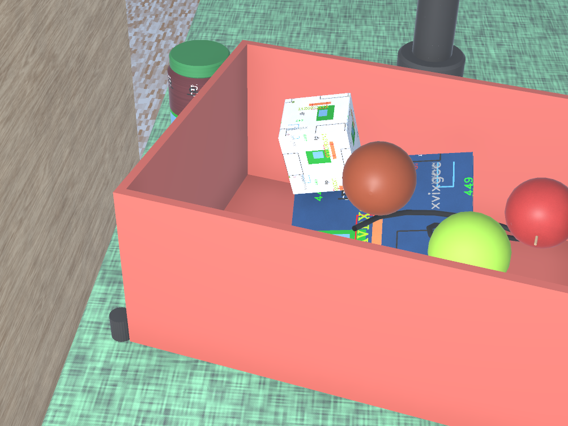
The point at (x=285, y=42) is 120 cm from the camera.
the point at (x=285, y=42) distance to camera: 120 cm
